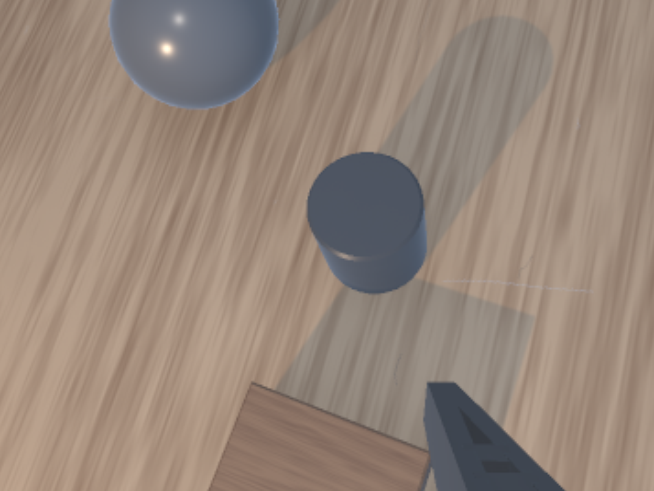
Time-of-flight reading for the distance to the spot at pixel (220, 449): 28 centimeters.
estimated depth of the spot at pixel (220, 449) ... 28 centimeters
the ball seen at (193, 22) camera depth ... 26.9 centimeters
